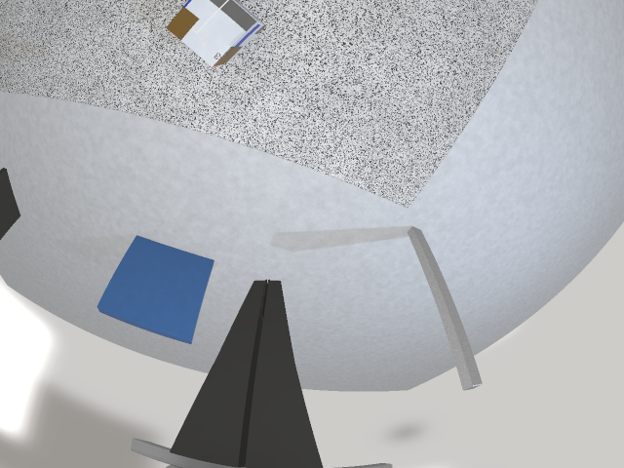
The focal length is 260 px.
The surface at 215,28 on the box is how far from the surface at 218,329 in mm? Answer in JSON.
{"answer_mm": 2739}
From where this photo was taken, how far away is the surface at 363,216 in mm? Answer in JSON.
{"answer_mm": 1530}
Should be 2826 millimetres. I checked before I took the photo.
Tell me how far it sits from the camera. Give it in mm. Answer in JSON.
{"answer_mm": 2826}
